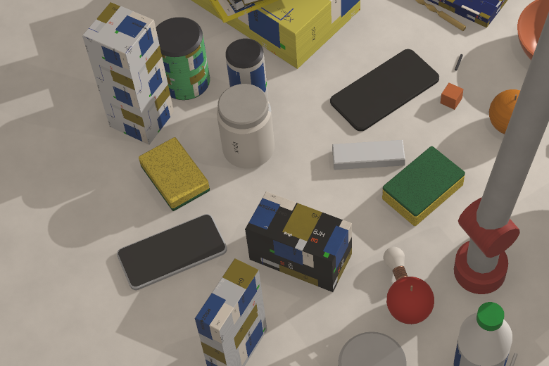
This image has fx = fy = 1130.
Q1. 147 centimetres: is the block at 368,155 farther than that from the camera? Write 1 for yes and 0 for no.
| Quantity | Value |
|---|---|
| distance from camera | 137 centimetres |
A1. 0.

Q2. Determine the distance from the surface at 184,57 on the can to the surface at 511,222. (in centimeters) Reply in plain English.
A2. Straight line: 45 centimetres.

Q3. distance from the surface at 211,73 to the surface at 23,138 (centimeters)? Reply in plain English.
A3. It comes to 25 centimetres.

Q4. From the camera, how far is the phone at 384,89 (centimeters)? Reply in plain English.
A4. 143 centimetres from the camera.

